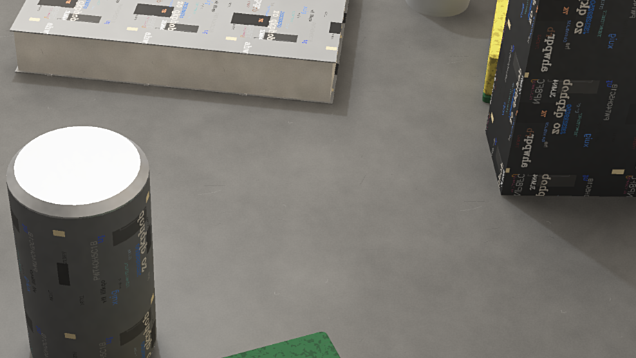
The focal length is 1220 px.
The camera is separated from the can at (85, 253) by 555 mm.
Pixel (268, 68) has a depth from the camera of 806 mm.
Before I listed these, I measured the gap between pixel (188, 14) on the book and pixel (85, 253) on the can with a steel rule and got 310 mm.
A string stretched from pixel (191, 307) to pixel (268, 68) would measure 203 mm.
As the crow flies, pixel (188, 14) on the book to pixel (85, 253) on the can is 310 mm.
